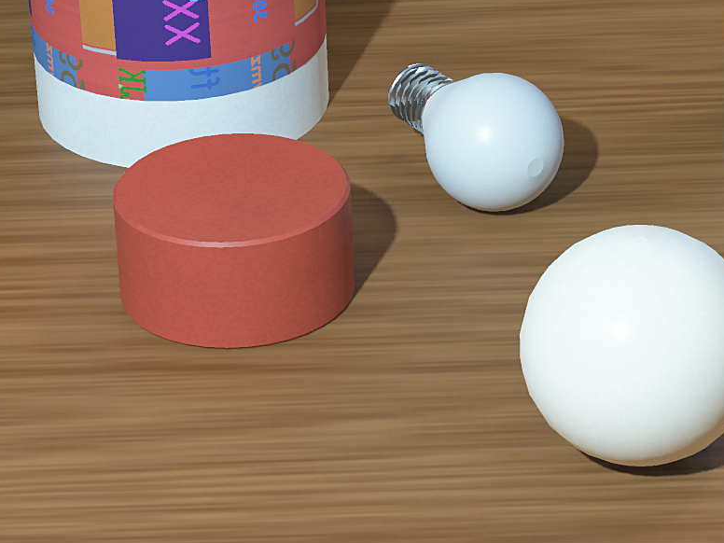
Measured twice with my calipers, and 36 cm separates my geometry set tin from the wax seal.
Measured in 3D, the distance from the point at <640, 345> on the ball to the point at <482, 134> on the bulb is 9.8 cm.
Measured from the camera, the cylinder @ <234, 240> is 61.4 cm away.
